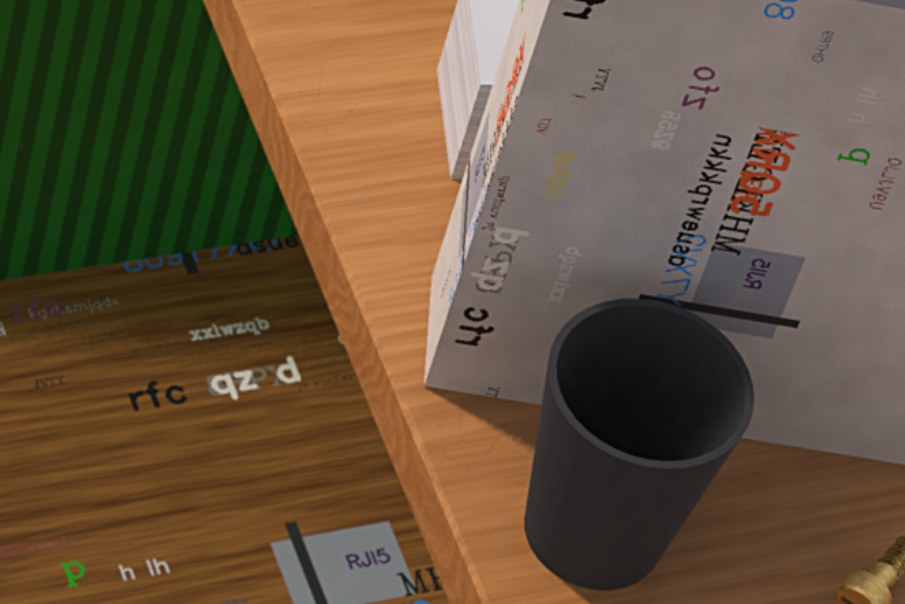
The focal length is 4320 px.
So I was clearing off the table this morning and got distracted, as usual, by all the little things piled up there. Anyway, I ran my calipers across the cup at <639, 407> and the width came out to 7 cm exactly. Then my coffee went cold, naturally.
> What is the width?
The width across the cup at <639, 407> works out to 7 cm.
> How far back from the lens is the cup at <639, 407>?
The cup at <639, 407> is at a depth of 162 cm.
